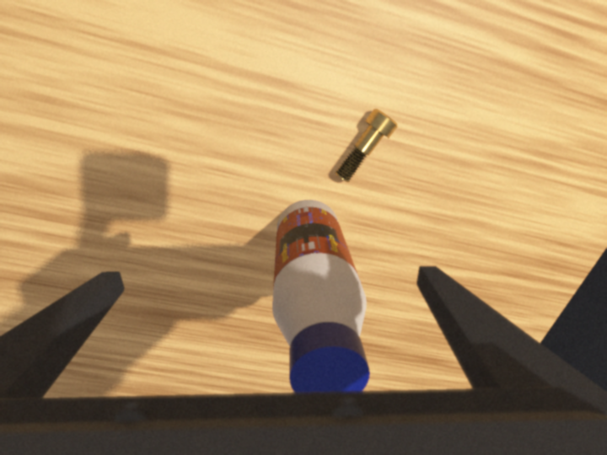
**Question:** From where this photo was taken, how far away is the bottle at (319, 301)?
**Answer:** 5.4 inches

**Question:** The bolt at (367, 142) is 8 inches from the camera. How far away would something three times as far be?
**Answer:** 24 inches

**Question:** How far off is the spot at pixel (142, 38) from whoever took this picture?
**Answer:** 7.4 inches

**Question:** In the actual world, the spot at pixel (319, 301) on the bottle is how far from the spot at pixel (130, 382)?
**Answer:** 9.9 inches

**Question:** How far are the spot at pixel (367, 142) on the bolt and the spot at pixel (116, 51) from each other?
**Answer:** 6.1 inches

